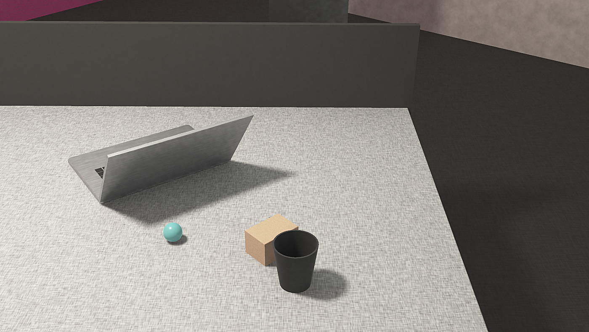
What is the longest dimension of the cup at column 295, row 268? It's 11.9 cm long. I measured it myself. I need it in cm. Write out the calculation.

True span ~ 11.9 cm, as given
There's nothing to calculate: the length is 11.9 cm.
